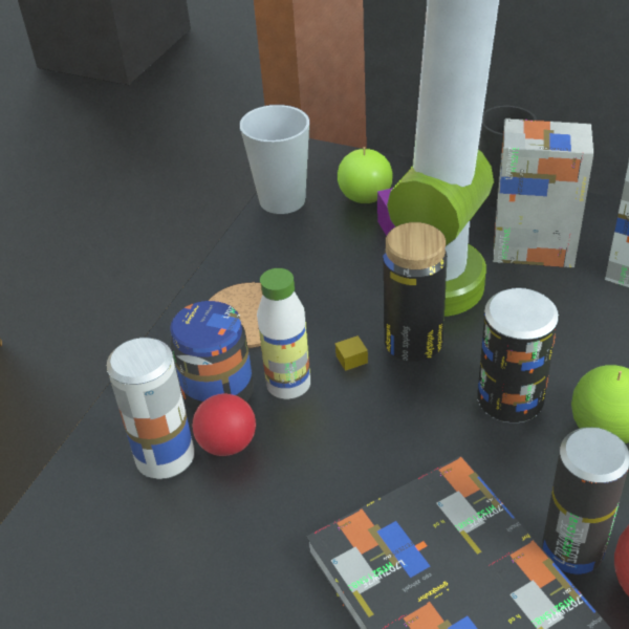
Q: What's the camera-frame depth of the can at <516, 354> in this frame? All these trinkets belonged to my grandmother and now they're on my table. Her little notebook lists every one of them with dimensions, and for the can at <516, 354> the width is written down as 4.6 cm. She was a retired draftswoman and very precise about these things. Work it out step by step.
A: Physical size = 4.6 cm (your figure)
Edge pixels: (481, 352), (550, 359)
Apparent size = √((550 − 481)² + (359 − 352)²) = 69 px
Focal length ≈ 930 px
Depth = focal length × physical size / apparent size = 930 × 4.6 / 69 = 62.0 cm
